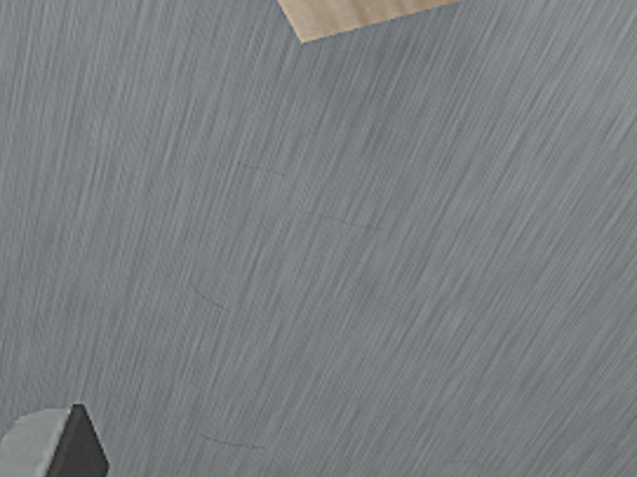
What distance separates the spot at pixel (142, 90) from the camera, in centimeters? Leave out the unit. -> 27
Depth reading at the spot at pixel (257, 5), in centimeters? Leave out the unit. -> 25
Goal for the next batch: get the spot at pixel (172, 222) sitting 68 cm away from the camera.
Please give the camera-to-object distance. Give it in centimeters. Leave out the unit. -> 29
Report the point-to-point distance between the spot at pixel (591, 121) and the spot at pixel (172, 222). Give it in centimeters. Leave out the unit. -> 10
